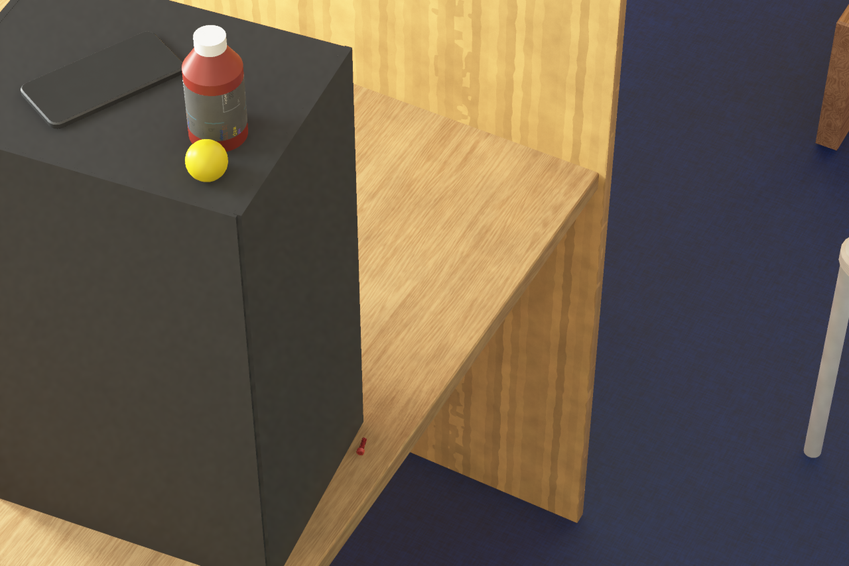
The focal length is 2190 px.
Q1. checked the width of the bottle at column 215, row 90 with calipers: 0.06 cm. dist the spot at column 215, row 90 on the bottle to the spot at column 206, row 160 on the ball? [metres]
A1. 0.07 m

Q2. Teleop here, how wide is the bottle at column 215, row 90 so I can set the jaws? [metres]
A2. 0.06 cm can't be right. It looks like about 0.06 m.

